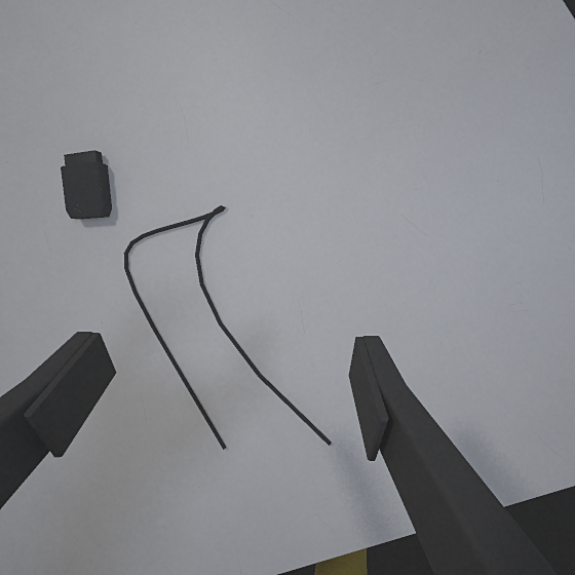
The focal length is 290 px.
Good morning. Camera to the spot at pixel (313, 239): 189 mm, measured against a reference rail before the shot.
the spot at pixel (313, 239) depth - 189 mm.
